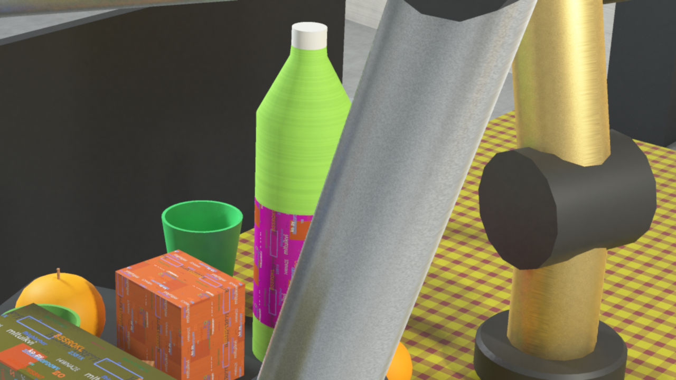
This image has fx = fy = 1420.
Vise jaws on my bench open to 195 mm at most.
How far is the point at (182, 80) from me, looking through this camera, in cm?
approximately 190.6 centimeters
